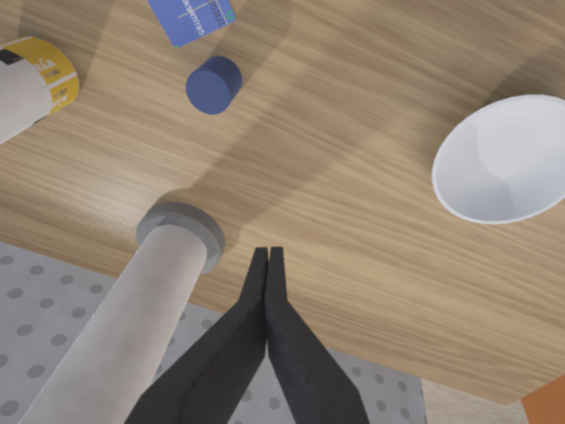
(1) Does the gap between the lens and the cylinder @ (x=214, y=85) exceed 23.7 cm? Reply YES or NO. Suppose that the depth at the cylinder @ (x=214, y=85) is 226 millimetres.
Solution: NO
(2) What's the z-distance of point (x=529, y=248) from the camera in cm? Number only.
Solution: 30
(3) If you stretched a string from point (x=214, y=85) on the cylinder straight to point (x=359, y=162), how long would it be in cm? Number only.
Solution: 12.2
